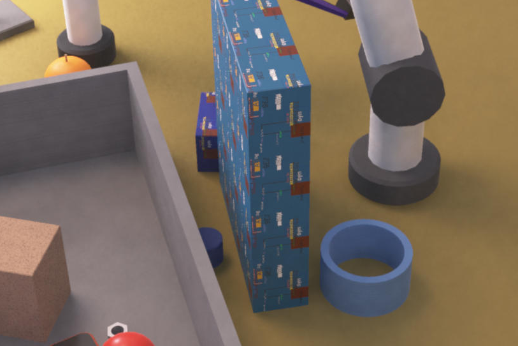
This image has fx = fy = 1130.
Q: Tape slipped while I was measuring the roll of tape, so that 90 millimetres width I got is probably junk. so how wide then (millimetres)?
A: I'd estimate 89 millimetres.
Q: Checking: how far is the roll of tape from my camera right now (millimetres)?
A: That's 1110 millimetres.
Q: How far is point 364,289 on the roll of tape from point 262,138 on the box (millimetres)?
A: Around 208 millimetres.
